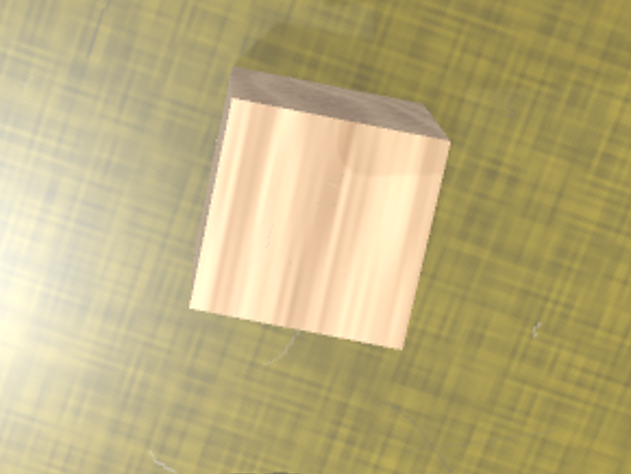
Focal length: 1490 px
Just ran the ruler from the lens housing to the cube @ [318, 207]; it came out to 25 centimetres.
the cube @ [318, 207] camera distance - 25 centimetres
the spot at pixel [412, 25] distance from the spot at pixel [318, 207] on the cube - 5 centimetres
